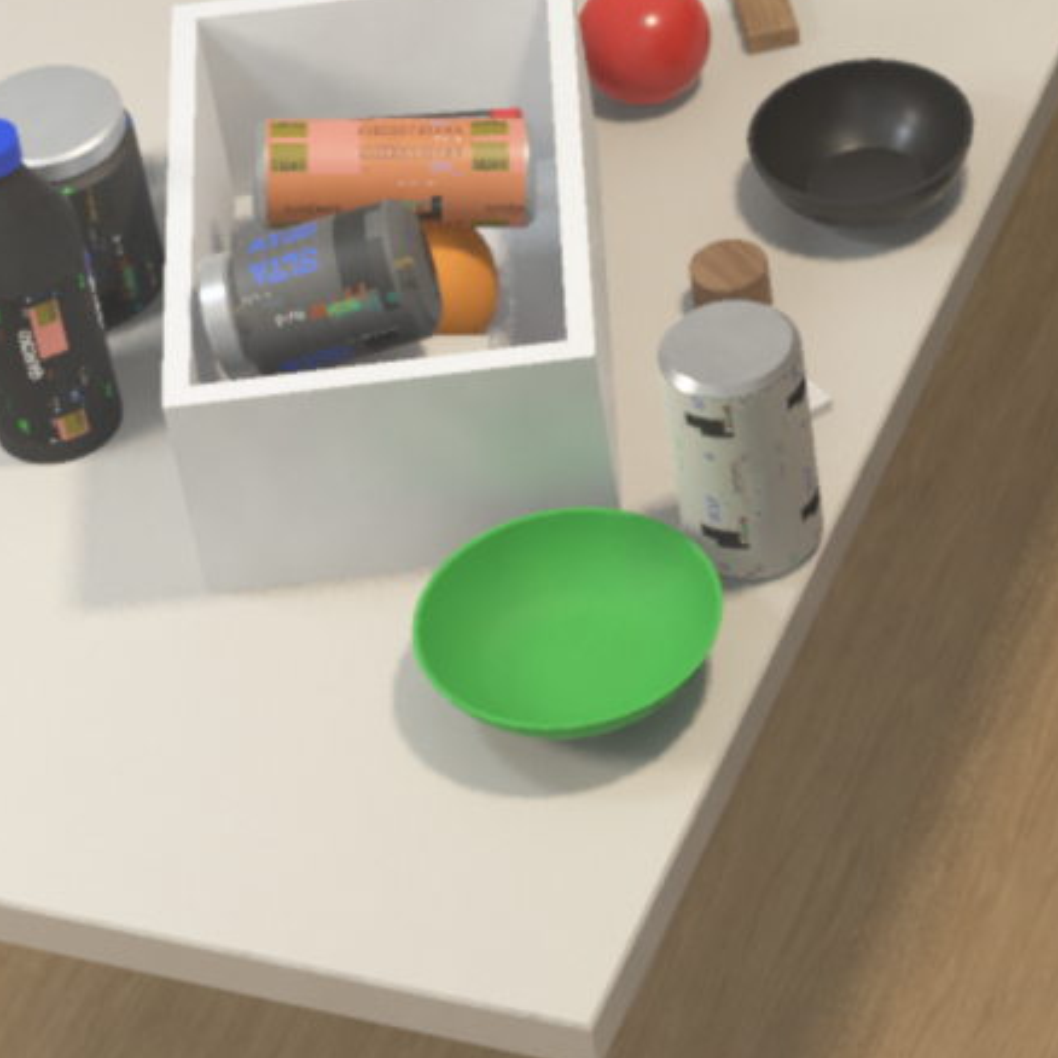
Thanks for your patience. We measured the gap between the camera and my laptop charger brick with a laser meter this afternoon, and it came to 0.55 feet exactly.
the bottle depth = 8 feet
